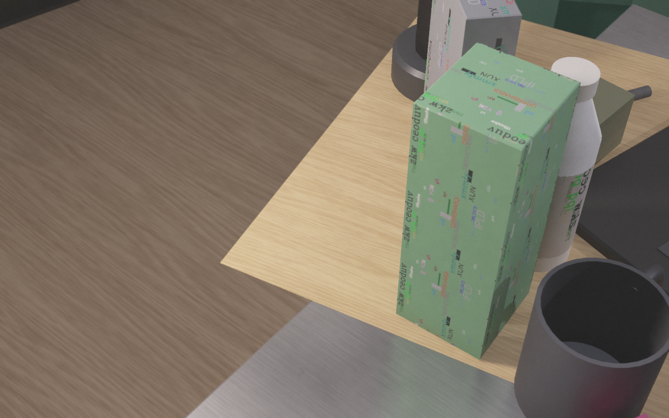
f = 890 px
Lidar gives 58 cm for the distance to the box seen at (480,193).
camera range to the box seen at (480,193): 58 cm
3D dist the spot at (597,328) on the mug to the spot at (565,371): 10 cm
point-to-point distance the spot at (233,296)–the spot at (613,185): 125 cm
